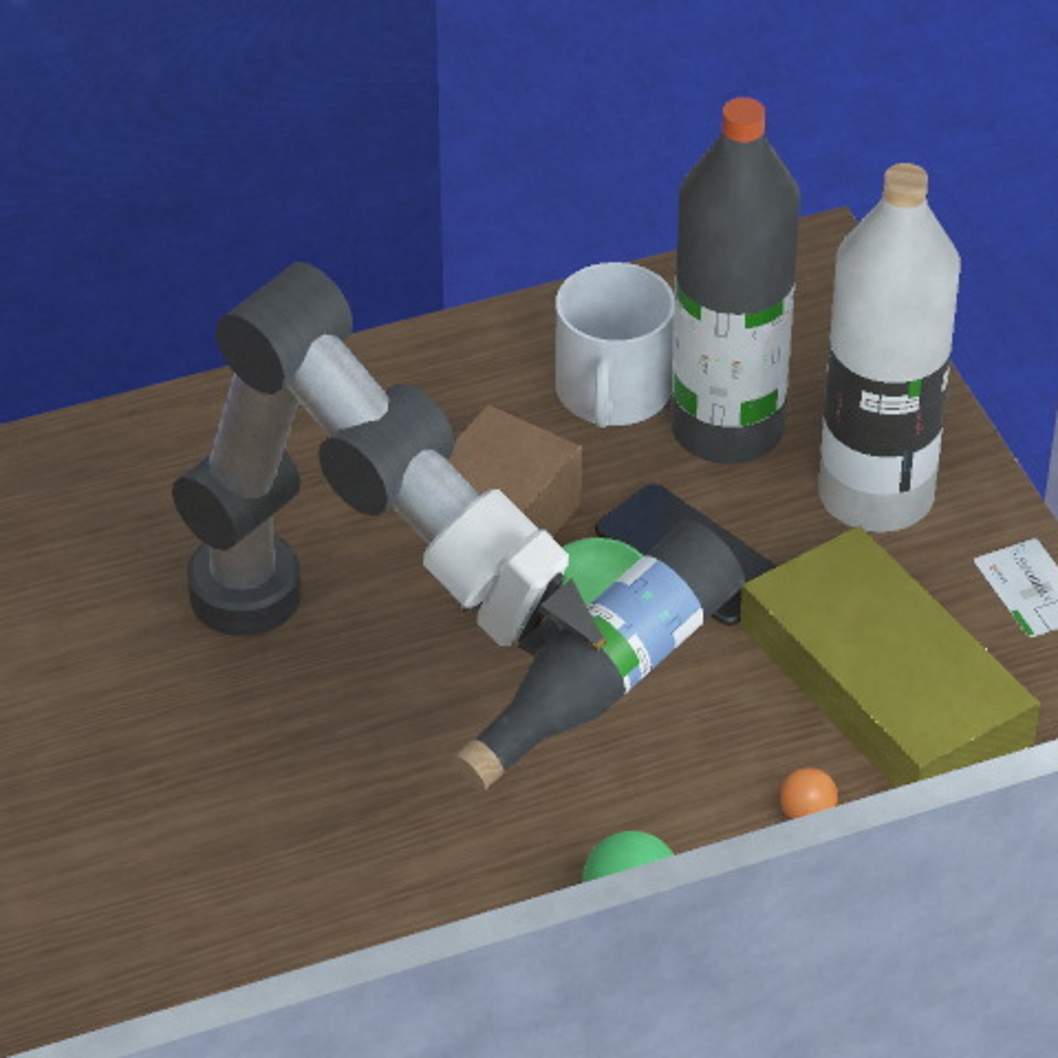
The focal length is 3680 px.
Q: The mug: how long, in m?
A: The longest visible dimension of the mug is 0.13m.
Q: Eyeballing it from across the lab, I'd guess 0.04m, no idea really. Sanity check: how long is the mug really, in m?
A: Along its longest axis, the mug measures 0.13m.
